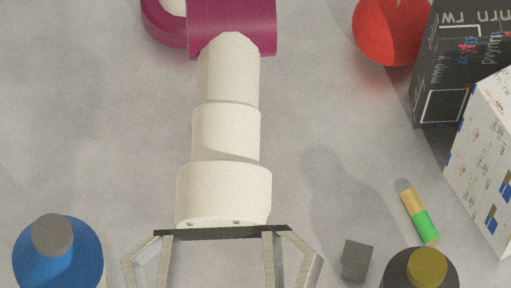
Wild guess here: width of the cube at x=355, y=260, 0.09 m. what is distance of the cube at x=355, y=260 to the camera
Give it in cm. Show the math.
Real span ≈ 2.3 cm
Edges: (341, 257), (368, 264)
Apparent span = √((368 - 341)² + (264 - 257)²) = 28 px
Focal length ≈ 1610 px
Distance = focal length × real span / apparent span = 1610 × 2.3 / 28 = 132.2 cm
